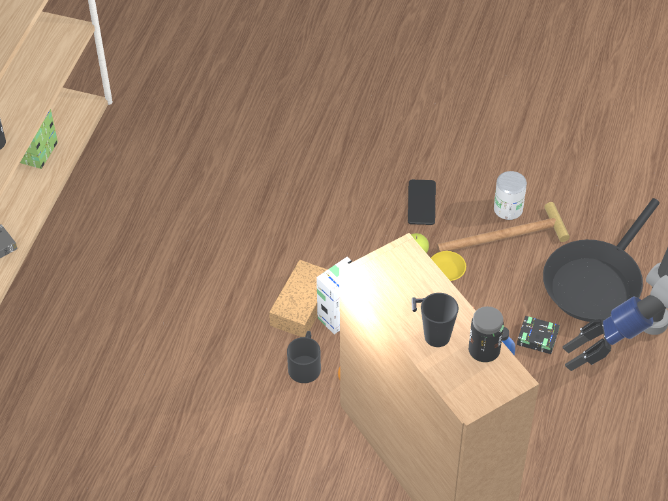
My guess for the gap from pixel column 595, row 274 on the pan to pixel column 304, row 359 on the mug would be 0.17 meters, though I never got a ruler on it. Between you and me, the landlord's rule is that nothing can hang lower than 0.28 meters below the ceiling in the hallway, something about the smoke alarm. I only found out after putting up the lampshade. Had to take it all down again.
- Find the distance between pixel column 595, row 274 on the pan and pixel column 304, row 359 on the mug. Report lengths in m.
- A string stretched from pixel column 595, row 274 on the pan to pixel column 304, row 359 on the mug would measure 0.75 meters.
